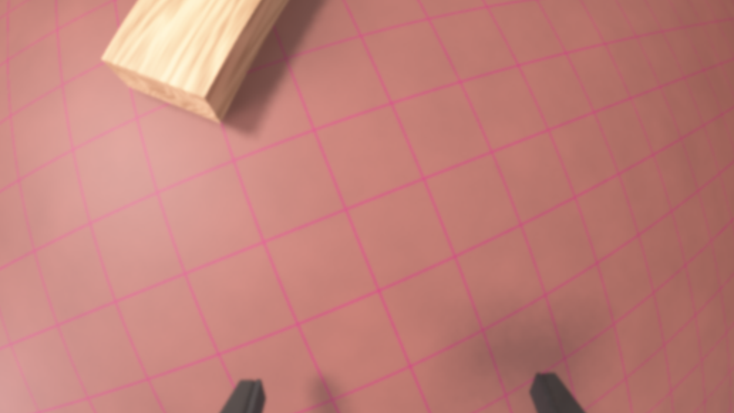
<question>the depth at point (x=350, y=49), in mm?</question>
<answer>~184 mm.</answer>
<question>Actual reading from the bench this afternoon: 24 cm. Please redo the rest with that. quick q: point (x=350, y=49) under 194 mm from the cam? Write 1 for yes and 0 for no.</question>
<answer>0</answer>
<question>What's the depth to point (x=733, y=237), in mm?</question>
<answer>~283 mm.</answer>
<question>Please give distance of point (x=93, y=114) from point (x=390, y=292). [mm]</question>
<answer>~219 mm.</answer>
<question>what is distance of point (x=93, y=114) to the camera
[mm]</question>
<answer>~211 mm.</answer>
